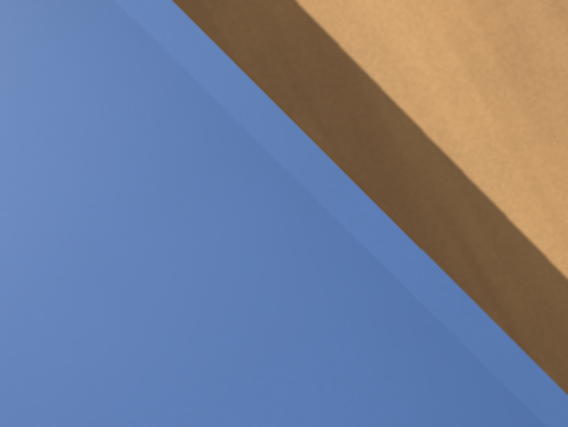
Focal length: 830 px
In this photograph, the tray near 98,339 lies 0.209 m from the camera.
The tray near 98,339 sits 0.209 m from the camera.
